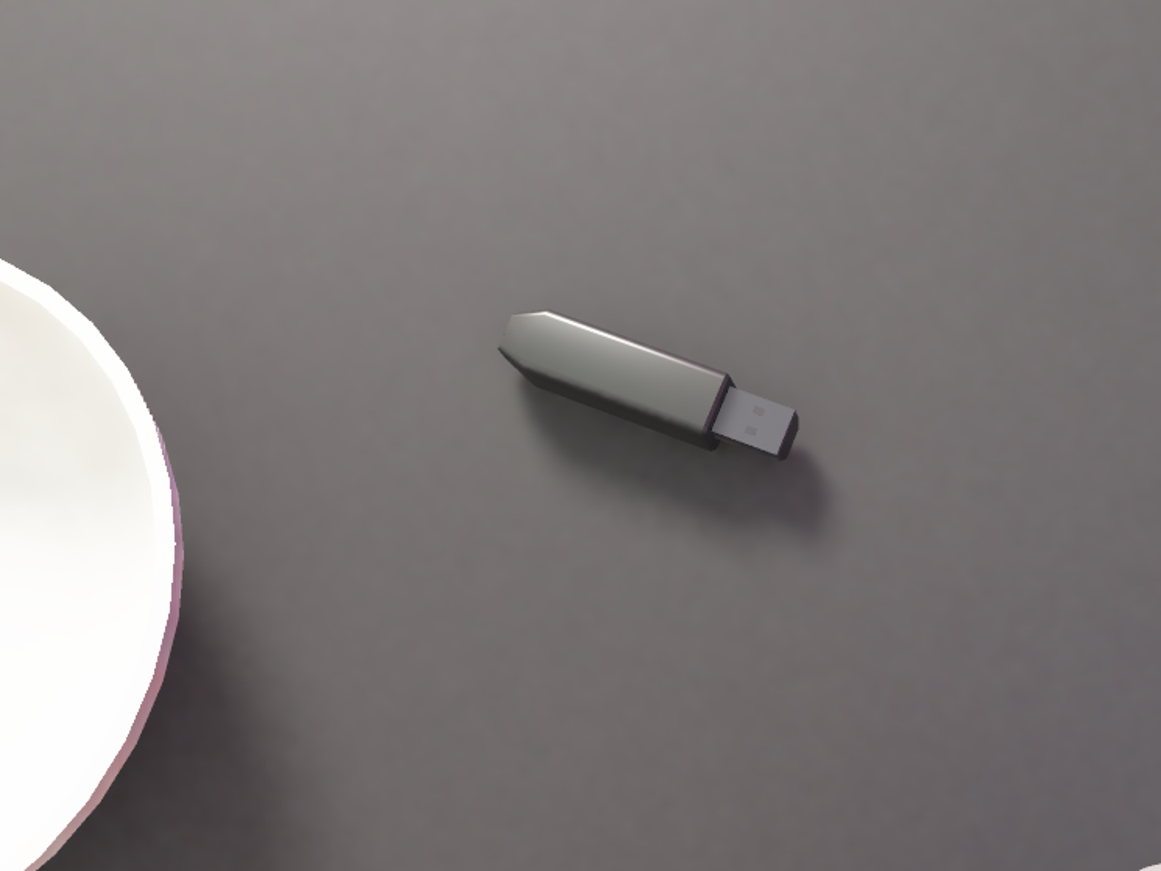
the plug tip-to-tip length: 5.2 cm
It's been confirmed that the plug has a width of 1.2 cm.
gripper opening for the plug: 1.2 cm
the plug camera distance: 36.7 cm
